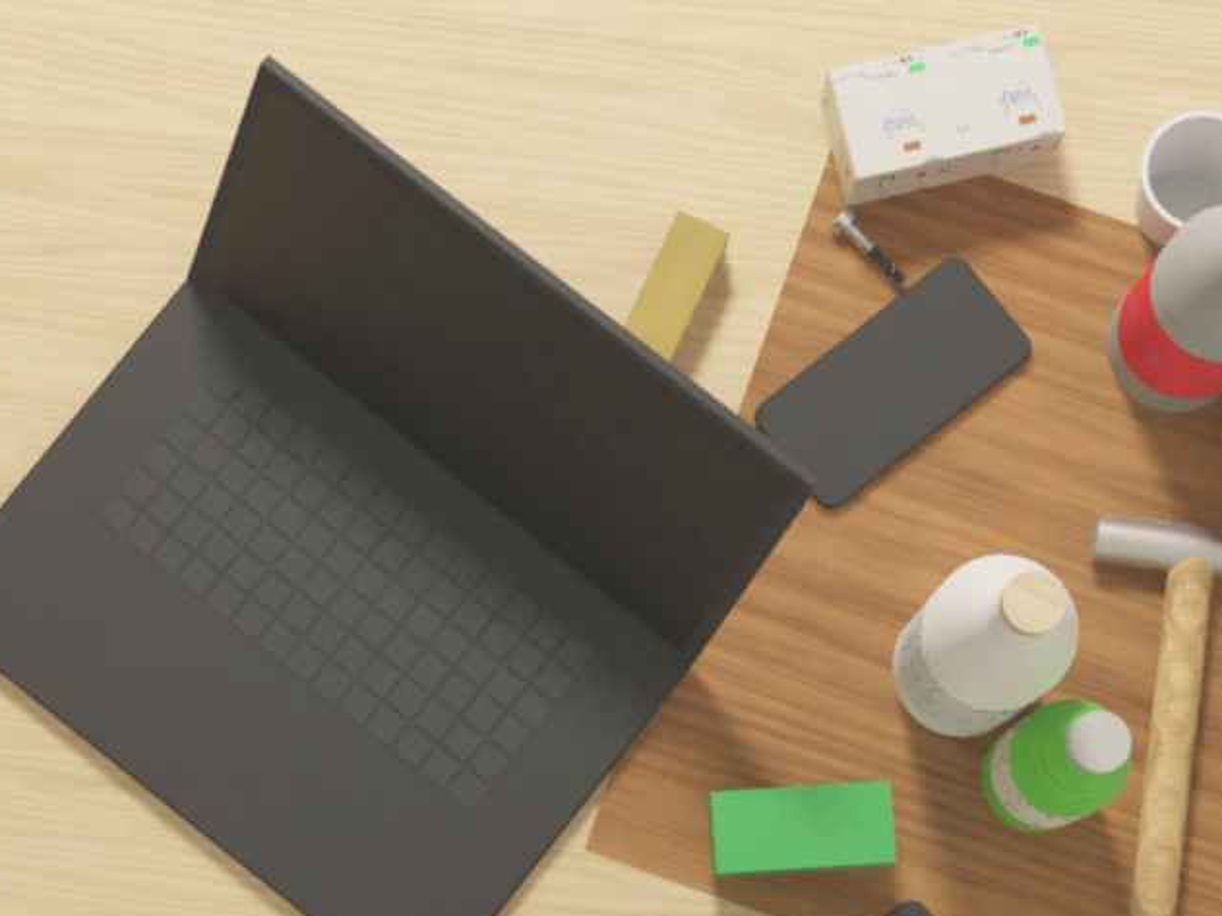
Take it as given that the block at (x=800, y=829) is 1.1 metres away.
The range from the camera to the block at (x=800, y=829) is 1.1 metres.
